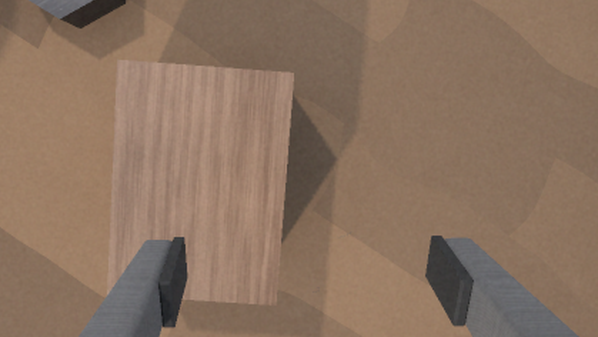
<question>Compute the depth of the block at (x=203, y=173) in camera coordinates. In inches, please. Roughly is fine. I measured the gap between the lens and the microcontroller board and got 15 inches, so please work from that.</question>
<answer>6</answer>
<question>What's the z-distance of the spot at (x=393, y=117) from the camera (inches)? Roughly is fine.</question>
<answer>8</answer>
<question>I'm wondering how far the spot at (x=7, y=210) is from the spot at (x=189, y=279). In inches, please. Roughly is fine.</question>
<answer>4</answer>
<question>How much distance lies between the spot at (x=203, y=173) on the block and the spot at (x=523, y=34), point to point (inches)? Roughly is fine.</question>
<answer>6</answer>
